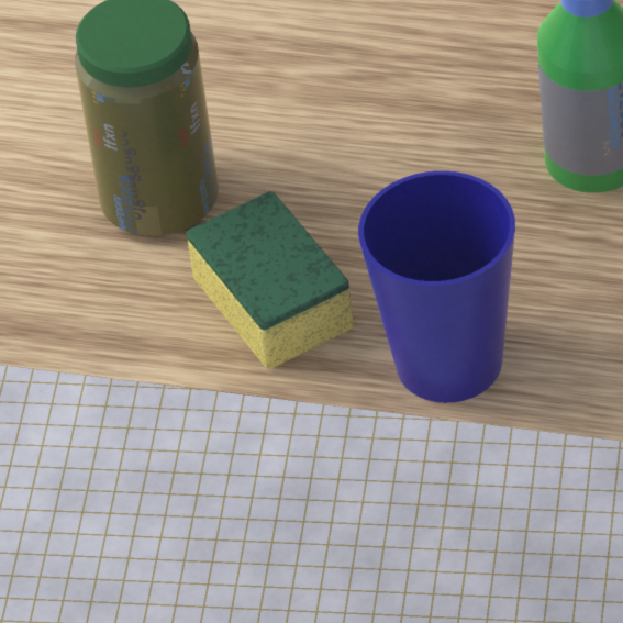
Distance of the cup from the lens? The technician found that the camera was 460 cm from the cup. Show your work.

Distance ≈ 460.0 cm (from the question)
Answer: 460.0 cm
